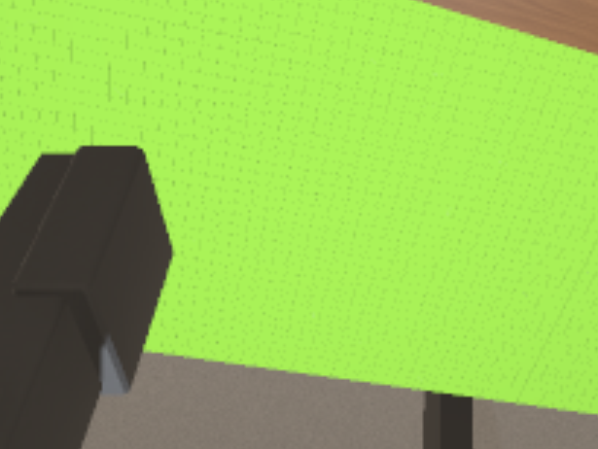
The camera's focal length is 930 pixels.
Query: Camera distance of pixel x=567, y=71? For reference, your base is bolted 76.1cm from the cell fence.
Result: About 43cm.
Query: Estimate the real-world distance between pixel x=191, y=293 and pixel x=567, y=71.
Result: Roughly 26.8cm in a straight line.
